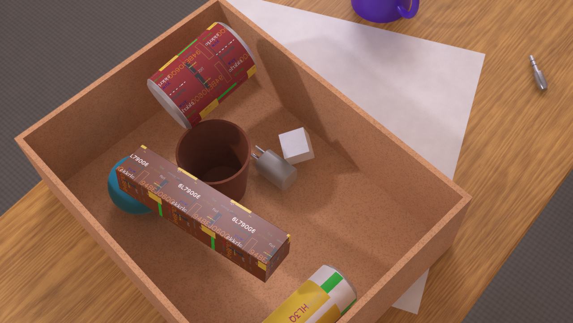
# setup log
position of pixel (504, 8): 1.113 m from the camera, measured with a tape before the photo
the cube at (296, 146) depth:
0.917 m.
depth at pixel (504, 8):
1.113 m.
